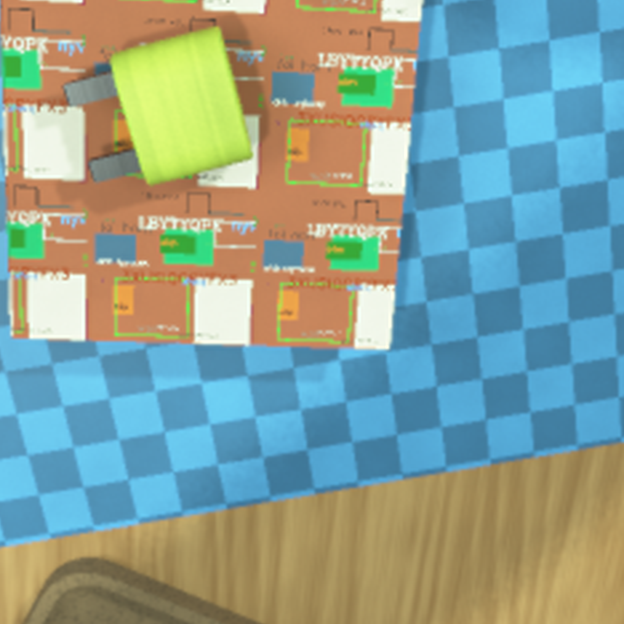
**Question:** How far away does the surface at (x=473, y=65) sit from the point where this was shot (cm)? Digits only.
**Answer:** 37.8

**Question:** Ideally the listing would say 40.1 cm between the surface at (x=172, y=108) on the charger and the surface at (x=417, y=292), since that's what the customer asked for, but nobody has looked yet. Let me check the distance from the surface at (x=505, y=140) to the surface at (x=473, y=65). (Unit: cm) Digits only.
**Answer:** 2.6

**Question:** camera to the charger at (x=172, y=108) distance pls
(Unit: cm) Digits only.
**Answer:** 32.6

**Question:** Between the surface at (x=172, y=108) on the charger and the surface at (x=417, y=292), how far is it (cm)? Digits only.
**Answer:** 11.6

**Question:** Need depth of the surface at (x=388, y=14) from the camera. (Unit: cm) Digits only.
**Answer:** 34.4

